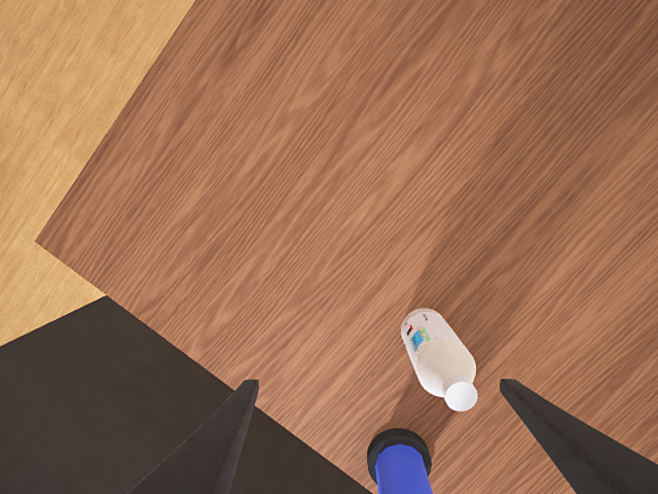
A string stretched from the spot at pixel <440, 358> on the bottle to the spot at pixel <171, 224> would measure 14.6 inches.
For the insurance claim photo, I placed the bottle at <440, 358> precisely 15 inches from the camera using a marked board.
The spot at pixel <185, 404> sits 32.5 inches from the camera.
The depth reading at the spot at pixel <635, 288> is 19.3 inches.
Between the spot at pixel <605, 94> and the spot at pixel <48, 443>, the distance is 36.1 inches.
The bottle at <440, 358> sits 15 inches from the camera.
